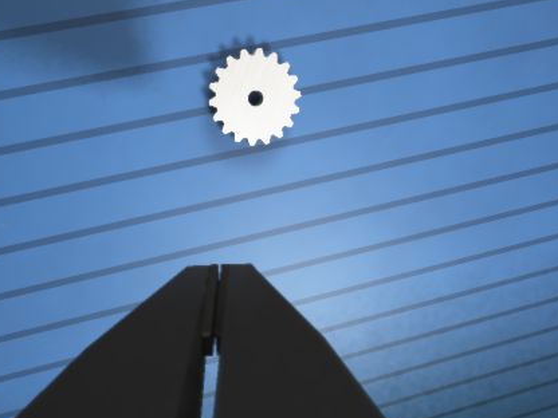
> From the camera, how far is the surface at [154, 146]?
approx. 19.7 centimetres
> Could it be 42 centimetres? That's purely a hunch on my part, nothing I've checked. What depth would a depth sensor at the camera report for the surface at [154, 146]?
approx. 19.7 centimetres
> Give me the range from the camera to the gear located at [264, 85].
approx. 19.2 centimetres
